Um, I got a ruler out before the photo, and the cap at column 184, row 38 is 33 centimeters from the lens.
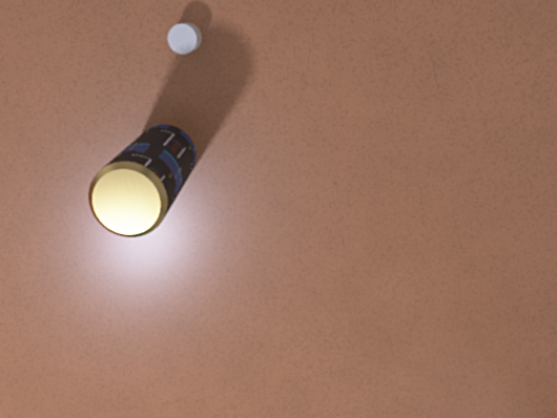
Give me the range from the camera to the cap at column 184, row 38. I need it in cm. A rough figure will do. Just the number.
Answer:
33
